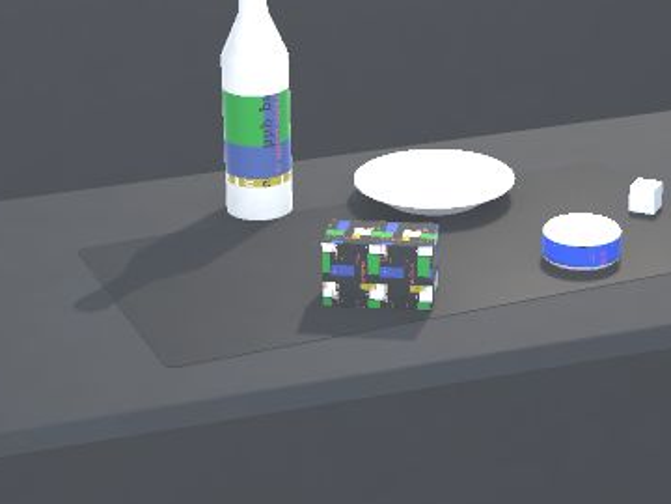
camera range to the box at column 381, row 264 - 250 cm
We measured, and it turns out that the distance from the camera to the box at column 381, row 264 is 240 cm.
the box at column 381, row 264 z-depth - 240 cm
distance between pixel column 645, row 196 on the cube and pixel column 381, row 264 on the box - 38 cm
